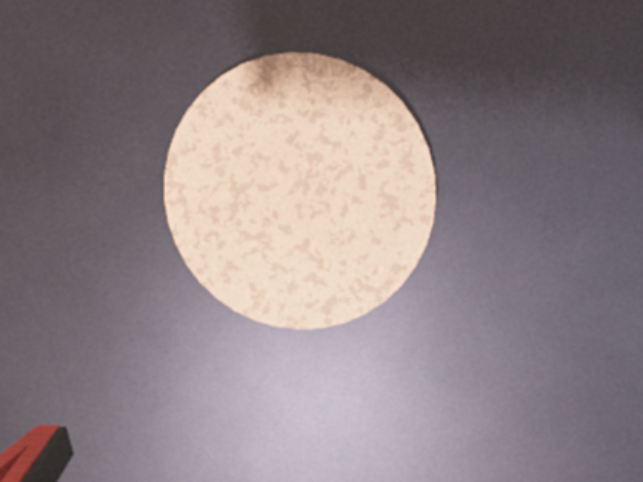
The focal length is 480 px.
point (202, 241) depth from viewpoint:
7 inches
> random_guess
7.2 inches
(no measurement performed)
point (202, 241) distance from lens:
7 inches
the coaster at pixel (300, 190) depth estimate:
6.7 inches
